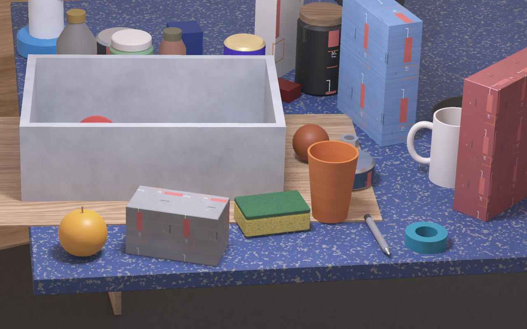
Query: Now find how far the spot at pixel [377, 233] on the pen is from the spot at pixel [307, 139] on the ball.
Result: 0.25 meters
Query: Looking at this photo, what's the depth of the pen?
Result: 2.67 meters
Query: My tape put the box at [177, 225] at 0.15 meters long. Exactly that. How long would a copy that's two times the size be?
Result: 0.3 meters
